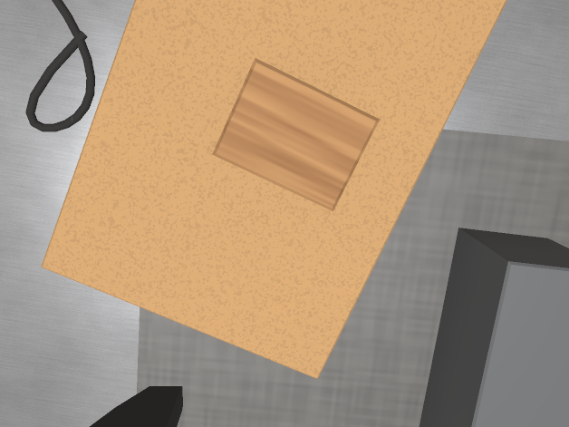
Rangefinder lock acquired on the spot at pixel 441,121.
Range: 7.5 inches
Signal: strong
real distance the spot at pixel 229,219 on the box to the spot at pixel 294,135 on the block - 2.6 inches
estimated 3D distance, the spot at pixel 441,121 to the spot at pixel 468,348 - 4.2 inches
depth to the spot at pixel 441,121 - 7.5 inches
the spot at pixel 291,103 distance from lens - 5.6 inches
